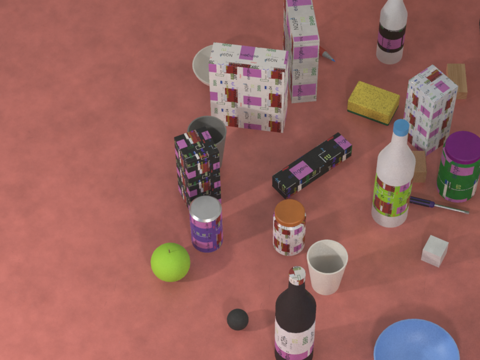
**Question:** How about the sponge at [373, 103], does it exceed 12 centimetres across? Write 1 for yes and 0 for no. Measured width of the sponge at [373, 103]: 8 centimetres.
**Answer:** 0

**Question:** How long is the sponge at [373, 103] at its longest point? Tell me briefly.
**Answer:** 11 centimetres.

